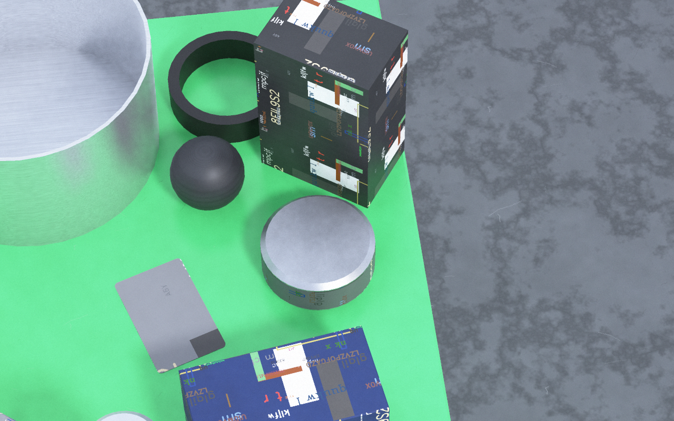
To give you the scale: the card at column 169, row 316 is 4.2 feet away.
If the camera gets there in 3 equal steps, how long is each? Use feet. It works out to 1.4 feet.
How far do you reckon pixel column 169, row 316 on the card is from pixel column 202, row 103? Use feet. Straight line: 0.6 feet.
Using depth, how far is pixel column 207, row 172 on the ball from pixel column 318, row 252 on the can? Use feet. Straight line: 0.3 feet.
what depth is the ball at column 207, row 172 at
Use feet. 4.2 feet.
